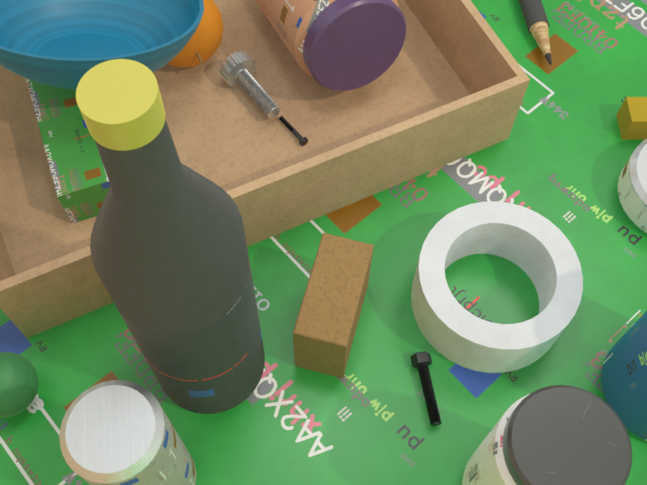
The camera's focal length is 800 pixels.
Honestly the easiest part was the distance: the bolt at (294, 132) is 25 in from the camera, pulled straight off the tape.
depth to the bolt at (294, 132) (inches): 25
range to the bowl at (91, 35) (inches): 24.2
